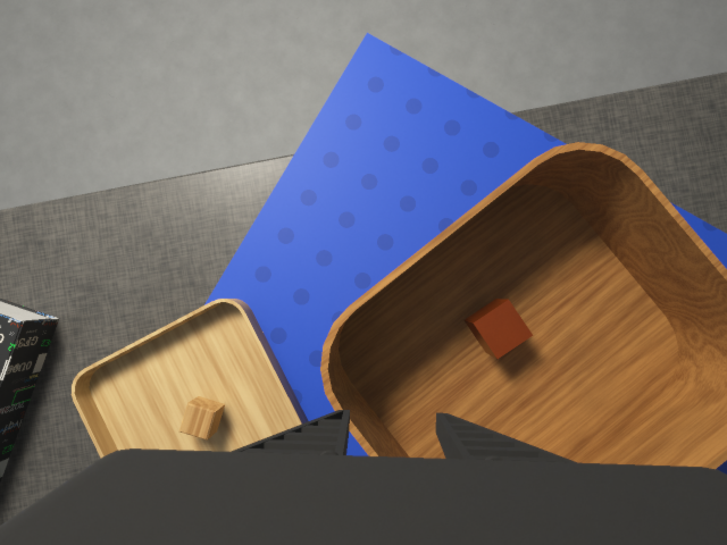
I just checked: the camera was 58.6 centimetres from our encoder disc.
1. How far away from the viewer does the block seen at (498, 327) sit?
28.8 centimetres
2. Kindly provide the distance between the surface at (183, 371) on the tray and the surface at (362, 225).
17.6 centimetres
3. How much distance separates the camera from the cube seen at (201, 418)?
29.7 centimetres
